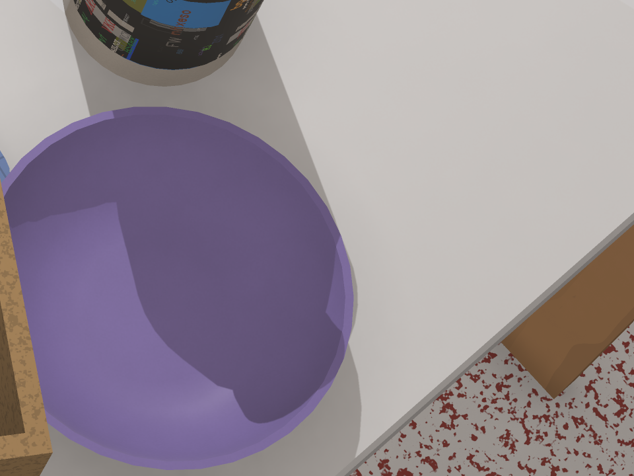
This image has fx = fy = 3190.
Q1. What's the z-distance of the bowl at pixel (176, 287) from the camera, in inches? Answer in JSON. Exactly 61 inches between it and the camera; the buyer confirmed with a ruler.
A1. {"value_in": 61}

